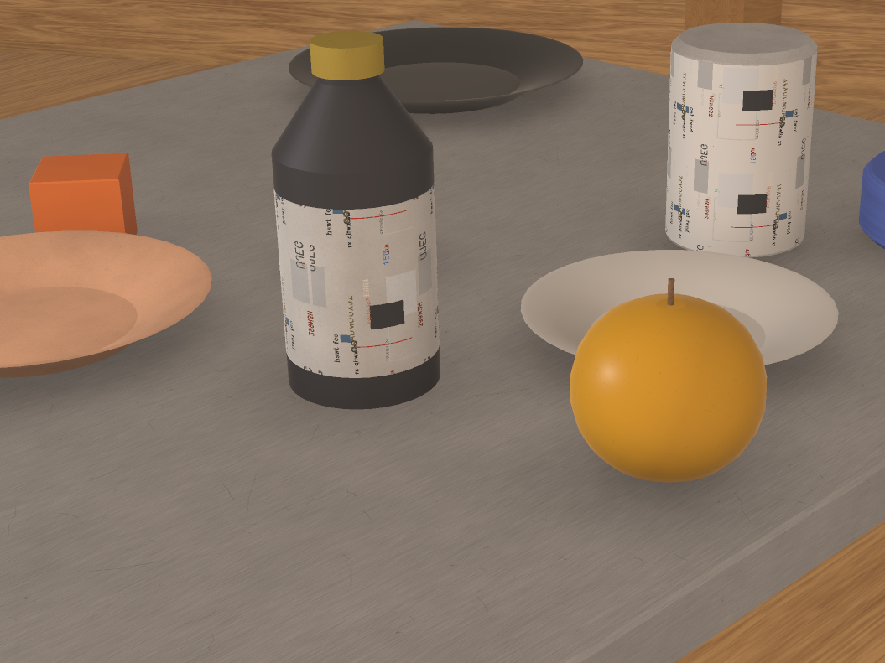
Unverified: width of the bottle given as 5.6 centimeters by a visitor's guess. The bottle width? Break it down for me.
Distance: about 68.9 cm
Edges: (277, 225), (434, 214)
Size in the image = sqrt((434 - 277)^2 + (225 - 214)^2) = 157 px
Focal length: about 1640 px
Real size = distance * size in the image / focal length = 68.9 * 157 / 1640 = 6.6 cm
